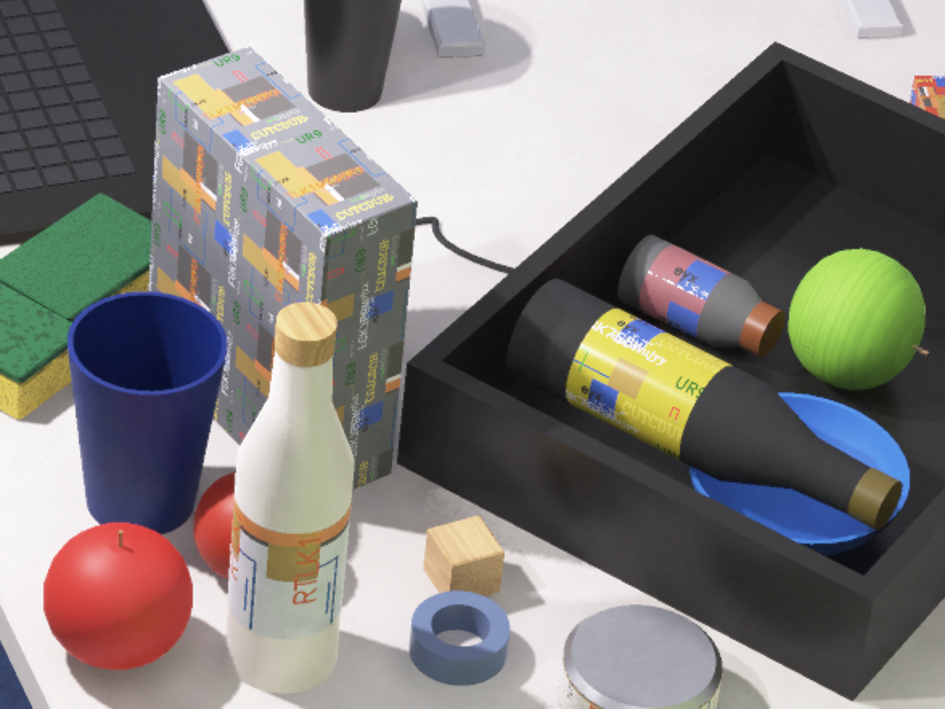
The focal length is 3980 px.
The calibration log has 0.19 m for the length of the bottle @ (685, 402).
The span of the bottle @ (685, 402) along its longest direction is 0.19 m.
